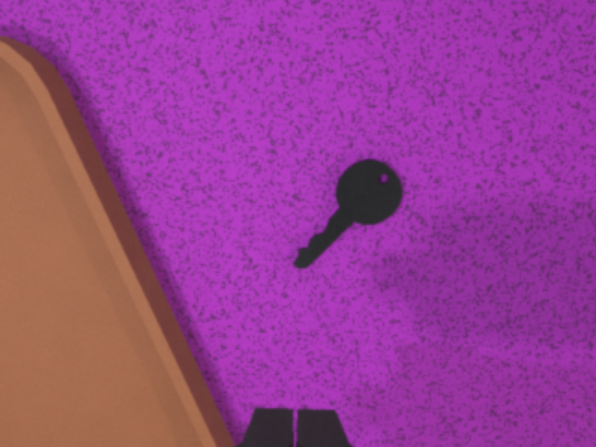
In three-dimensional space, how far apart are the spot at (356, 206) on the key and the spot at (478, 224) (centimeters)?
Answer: 5 centimetres
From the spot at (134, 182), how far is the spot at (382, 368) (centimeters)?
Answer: 13.2 centimetres
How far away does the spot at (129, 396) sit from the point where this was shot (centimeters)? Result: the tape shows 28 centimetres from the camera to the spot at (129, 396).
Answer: 28 centimetres
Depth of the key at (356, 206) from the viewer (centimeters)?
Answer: 25.9 centimetres
